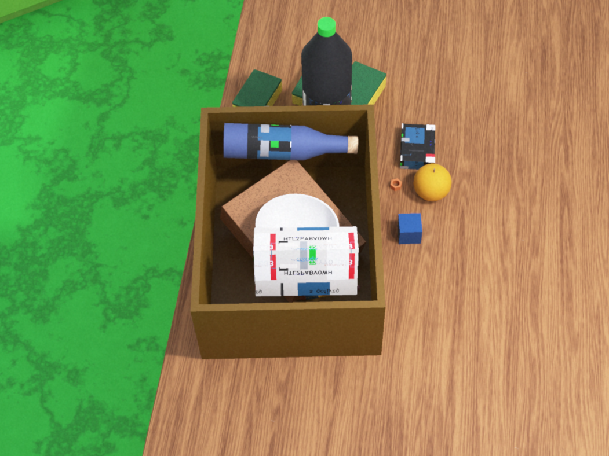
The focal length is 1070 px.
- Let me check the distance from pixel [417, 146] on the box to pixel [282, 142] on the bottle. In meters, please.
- ~0.29 metres
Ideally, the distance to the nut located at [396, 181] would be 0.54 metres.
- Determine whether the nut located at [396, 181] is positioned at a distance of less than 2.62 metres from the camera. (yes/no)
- yes
